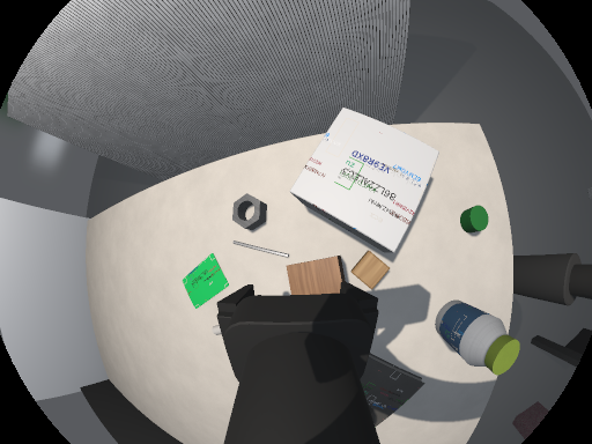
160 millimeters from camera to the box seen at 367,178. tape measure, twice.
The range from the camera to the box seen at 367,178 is 160 millimeters.
